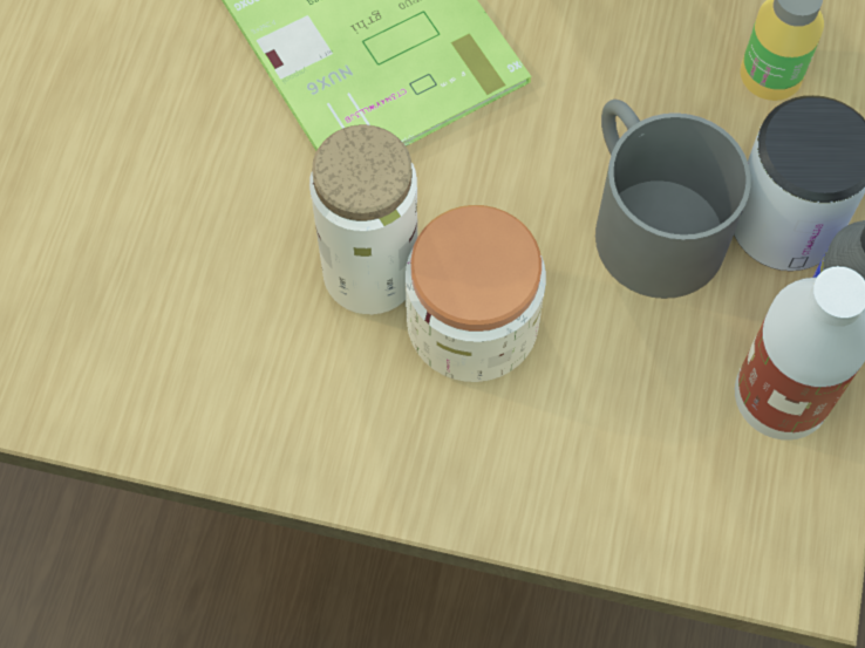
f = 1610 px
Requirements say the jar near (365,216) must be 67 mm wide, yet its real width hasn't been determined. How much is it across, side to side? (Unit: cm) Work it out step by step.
Depth ≈ 93.9 cm
Endpoints: (314, 220), (416, 218)
Apparent size = √((416 - 314)² + (220 - 218)²) = 102 px
Physical size = depth · apparent size / focal length = 93.9 · 102 / 1610 = 5.9 cm
